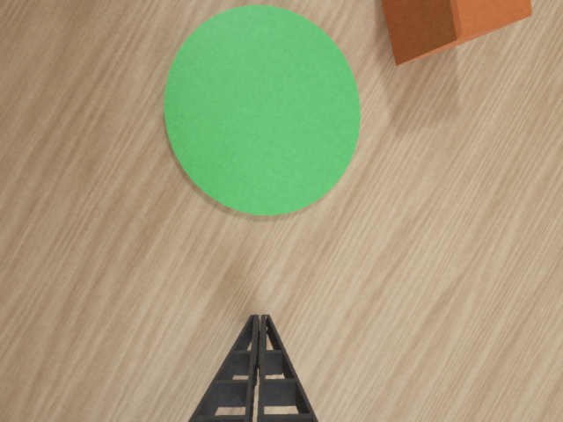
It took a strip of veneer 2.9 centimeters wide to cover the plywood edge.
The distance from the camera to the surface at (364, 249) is 18 centimeters.
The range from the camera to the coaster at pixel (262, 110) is 14.8 centimeters.
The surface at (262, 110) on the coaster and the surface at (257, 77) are 1.4 centimeters apart.
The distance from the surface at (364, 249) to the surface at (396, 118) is 7.2 centimeters.
